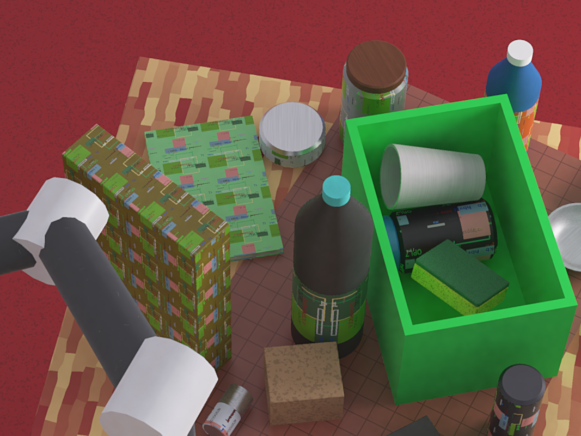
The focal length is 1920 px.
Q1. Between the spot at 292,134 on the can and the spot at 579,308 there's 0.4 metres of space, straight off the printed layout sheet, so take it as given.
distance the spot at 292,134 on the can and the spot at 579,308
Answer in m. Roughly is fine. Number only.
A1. 0.4

